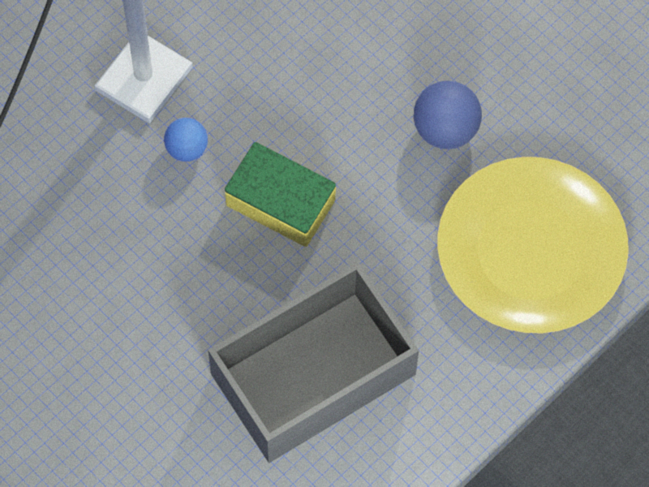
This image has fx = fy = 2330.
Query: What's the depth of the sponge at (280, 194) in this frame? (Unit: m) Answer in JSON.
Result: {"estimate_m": 2.23}
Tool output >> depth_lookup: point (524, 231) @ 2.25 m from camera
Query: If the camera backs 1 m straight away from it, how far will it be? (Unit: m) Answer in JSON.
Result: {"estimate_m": 3.25}
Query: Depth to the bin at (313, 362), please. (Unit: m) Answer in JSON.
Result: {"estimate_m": 2.2}
